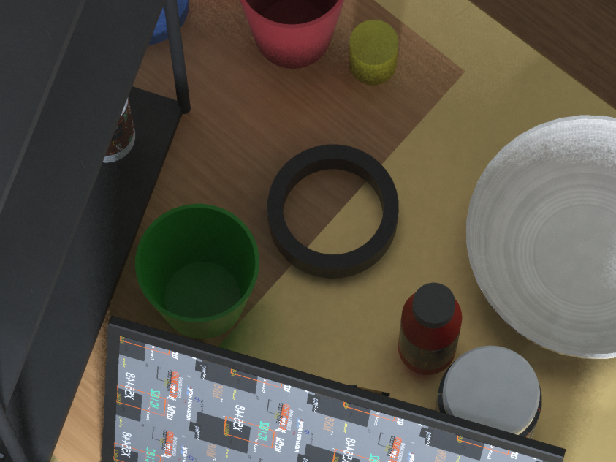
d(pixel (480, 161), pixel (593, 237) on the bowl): 0.1 m
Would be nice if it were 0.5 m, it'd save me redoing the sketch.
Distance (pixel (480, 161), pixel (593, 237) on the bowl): 0.1 m
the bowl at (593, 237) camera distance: 1.88 m
